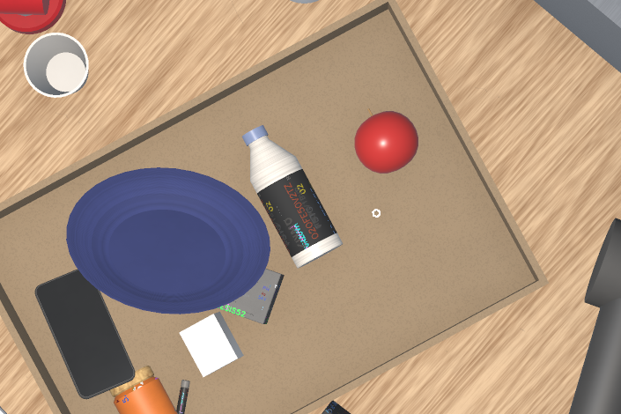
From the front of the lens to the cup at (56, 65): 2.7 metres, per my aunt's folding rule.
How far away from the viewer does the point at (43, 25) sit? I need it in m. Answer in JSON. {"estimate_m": 2.68}
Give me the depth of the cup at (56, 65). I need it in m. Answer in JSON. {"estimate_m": 2.7}
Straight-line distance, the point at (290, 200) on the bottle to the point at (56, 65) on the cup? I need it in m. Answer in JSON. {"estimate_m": 0.31}
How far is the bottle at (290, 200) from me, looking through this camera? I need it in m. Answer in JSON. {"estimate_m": 2.63}
